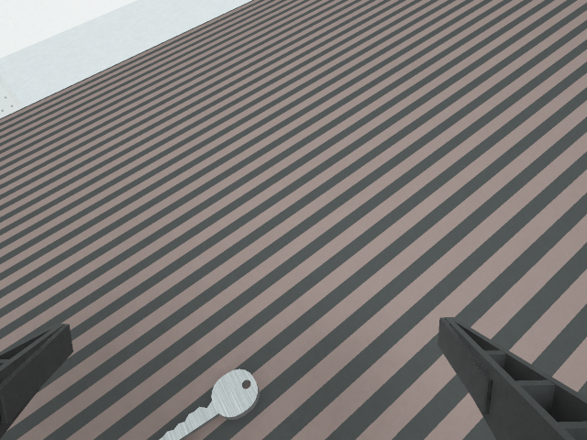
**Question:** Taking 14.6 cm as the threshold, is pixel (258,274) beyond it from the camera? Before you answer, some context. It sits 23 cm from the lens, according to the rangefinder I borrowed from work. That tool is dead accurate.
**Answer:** yep

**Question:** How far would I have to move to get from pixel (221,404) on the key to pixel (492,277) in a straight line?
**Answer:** ~13.5 cm

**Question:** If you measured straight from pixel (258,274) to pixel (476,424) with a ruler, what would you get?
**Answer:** ~12.2 cm

